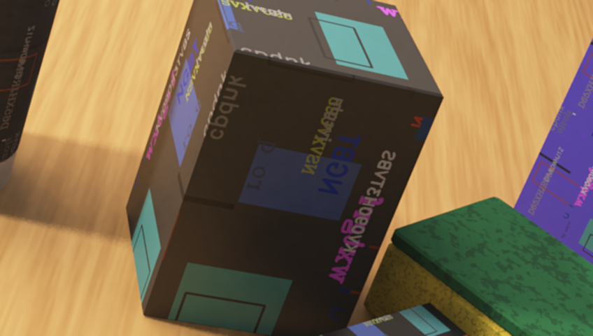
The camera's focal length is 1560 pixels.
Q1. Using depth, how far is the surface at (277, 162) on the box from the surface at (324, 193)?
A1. About 22mm

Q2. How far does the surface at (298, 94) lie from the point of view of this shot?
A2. About 523mm

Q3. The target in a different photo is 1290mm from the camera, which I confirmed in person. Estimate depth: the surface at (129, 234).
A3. About 604mm

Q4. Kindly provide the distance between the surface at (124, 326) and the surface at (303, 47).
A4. About 118mm

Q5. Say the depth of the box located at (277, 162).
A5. About 536mm

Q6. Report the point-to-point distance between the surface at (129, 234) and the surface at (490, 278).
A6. About 140mm

